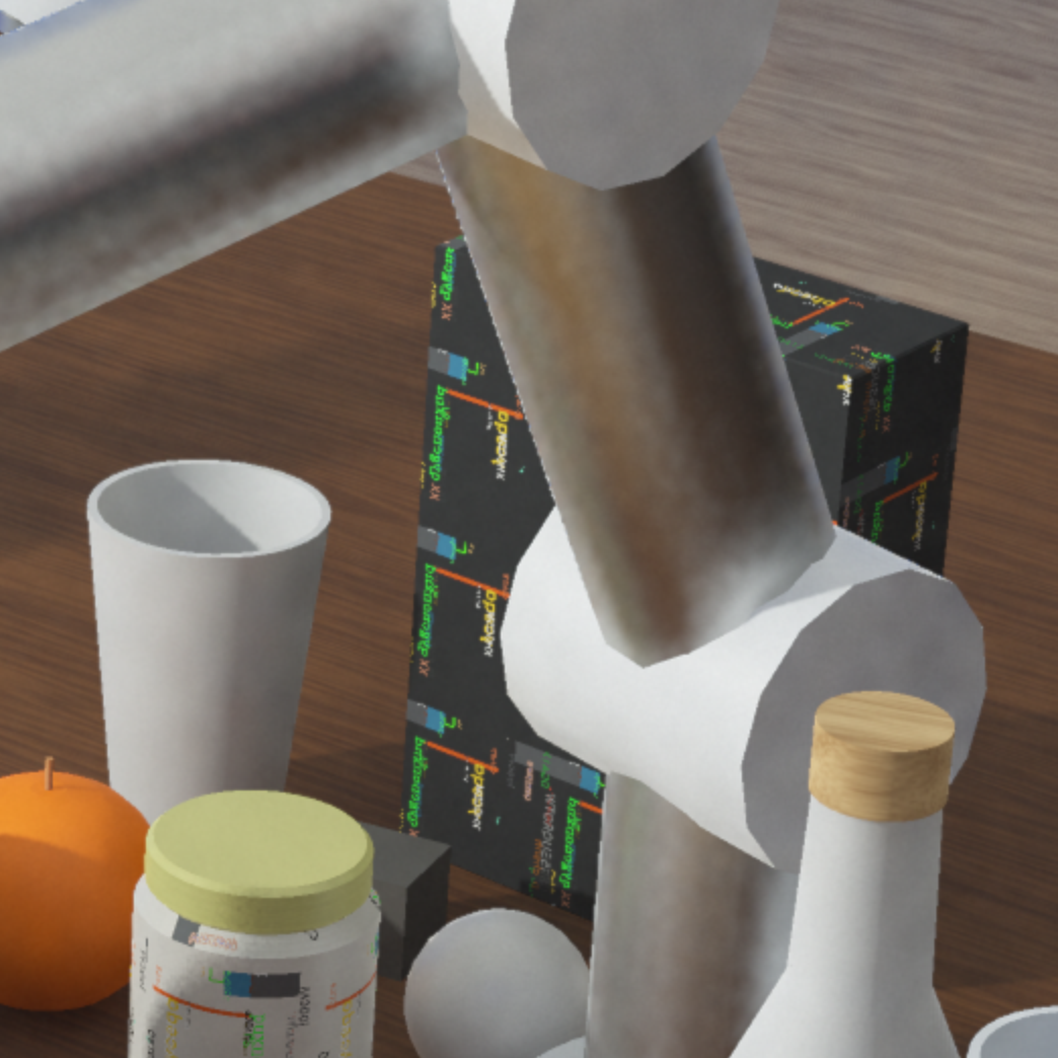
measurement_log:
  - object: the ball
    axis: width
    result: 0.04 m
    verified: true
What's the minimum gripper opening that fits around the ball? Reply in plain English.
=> That's given as 0.04 m.
